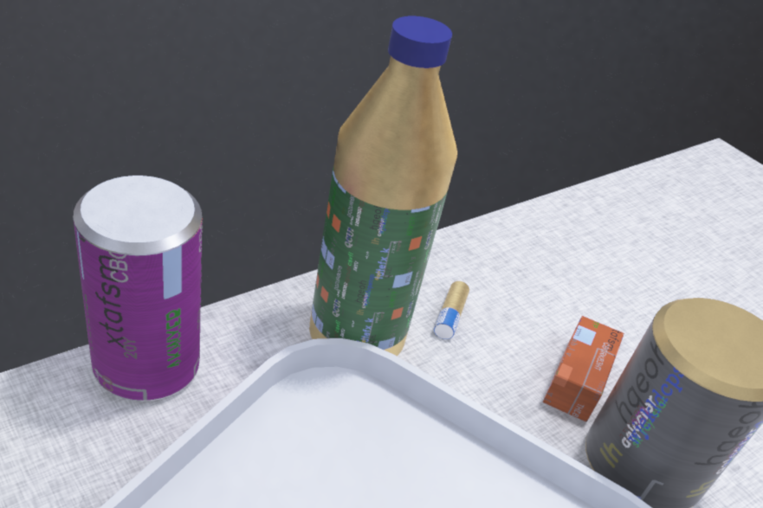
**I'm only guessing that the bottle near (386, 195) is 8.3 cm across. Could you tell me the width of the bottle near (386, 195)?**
That'd be about 6.4 cm.

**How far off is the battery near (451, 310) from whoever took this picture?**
It's about 54.8 cm away.

